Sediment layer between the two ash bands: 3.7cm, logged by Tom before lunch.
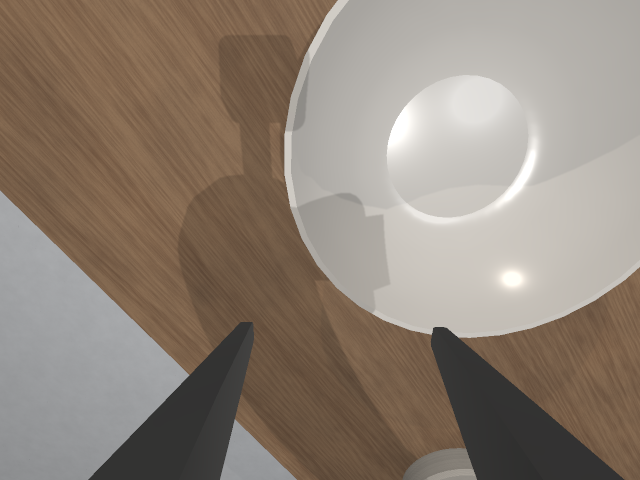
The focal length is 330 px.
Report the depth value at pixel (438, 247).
19.6cm.
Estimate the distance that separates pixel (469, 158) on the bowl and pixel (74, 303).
131.5cm.
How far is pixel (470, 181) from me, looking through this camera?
18.7cm.
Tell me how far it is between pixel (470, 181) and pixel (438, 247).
4.2cm.
